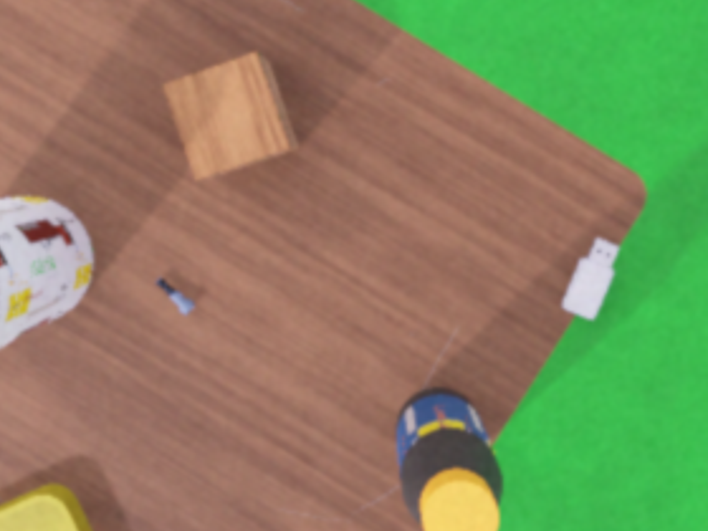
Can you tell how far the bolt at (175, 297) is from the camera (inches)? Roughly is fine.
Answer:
approximately 18 inches
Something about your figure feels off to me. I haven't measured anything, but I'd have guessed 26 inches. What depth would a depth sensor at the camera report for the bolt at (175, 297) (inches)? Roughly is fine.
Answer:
approximately 18 inches
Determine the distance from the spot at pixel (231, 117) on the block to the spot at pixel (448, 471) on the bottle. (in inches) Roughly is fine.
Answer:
approximately 7 inches
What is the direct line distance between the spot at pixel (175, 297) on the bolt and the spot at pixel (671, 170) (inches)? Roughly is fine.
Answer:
approximately 10 inches
